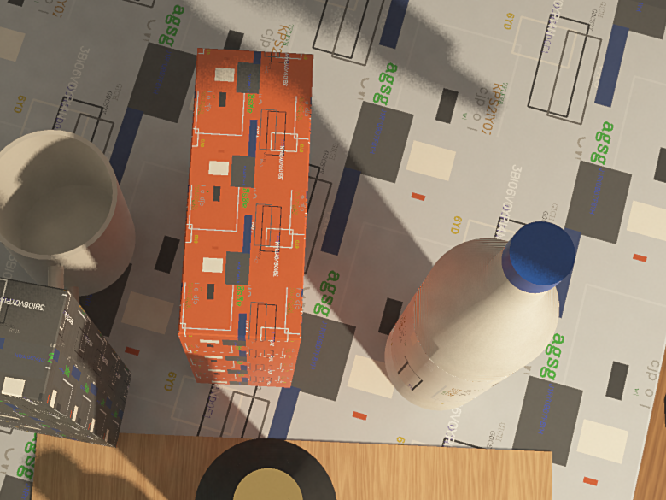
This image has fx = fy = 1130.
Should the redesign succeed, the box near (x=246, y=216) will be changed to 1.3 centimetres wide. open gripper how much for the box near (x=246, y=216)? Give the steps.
Depth: about 61.8 cm
Endpoints: (186, 214), (306, 221)
Size in pixels = sqrt((306 - 186)^2 + (221 - 214)^2) = 120 px
Actual size = depth * size in pixels / focal length = 61.8 * 120 / 1130 = 6.6 cm
